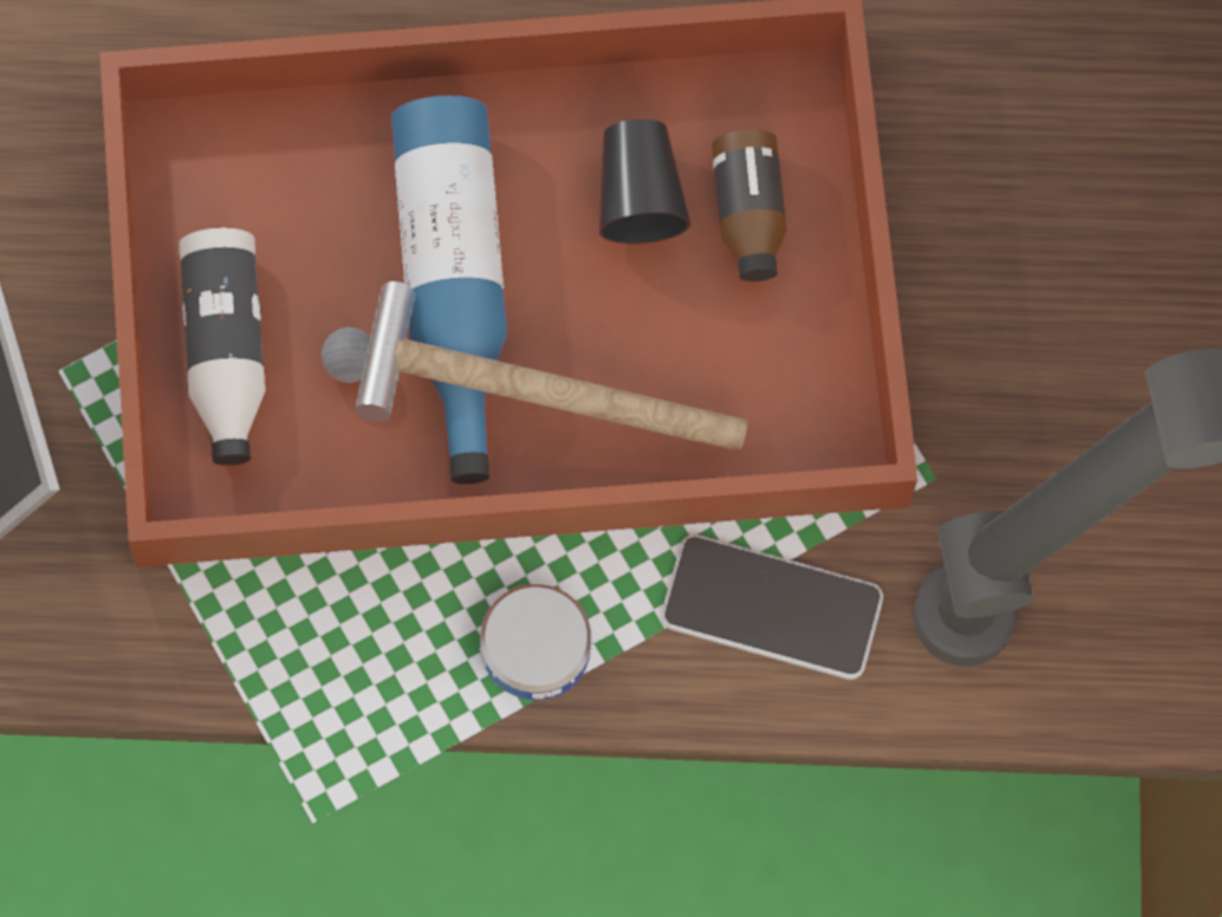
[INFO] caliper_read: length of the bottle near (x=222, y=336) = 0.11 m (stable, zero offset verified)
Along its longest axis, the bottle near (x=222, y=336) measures 0.11 m.
